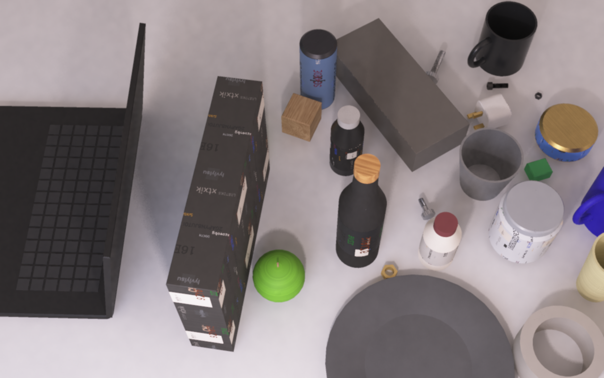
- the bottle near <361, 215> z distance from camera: 985 millimetres.
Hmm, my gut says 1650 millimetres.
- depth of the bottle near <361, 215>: 985 millimetres.
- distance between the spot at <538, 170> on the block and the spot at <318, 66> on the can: 349 millimetres.
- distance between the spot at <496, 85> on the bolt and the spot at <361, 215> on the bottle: 396 millimetres.
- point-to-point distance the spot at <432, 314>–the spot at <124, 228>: 433 millimetres.
